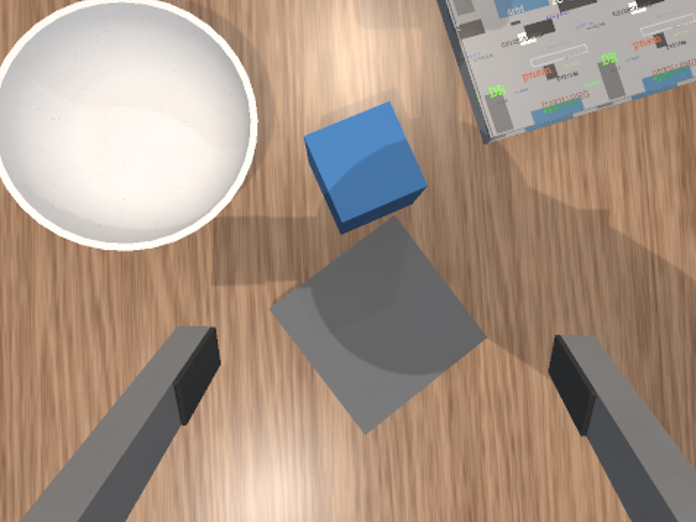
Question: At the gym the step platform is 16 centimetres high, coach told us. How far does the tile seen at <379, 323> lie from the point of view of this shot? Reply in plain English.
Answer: The camera sees the tile seen at <379, 323> at a depth of 22 centimetres.

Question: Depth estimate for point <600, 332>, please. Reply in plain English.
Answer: The camera sees point <600, 332> at a depth of 23 centimetres.

